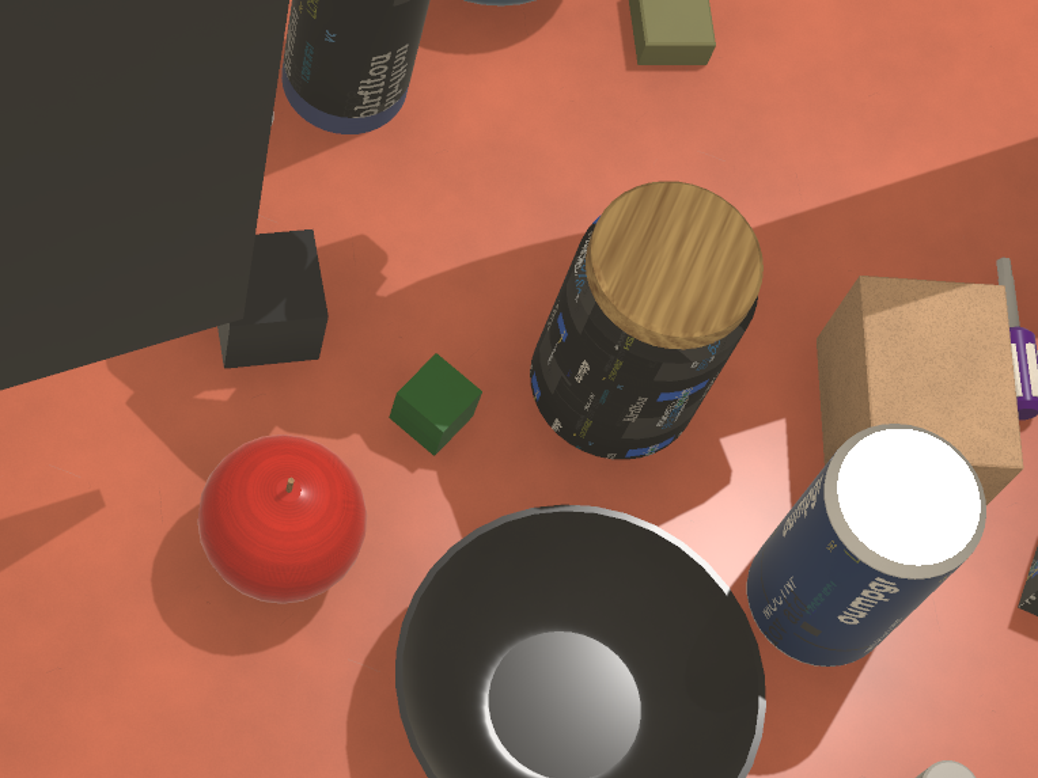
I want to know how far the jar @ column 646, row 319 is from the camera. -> Roughly 0.899 m
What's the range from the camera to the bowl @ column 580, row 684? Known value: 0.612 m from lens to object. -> 0.612 m
